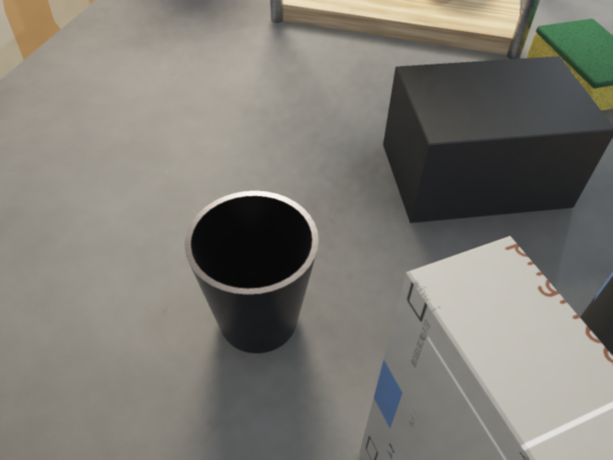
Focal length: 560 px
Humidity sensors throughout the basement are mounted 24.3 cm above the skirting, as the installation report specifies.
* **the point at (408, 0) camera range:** 56.4 cm.
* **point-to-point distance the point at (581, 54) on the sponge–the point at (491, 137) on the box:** 20.3 cm.
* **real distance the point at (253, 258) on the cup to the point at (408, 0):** 36.3 cm.
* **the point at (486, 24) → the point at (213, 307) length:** 40.4 cm.
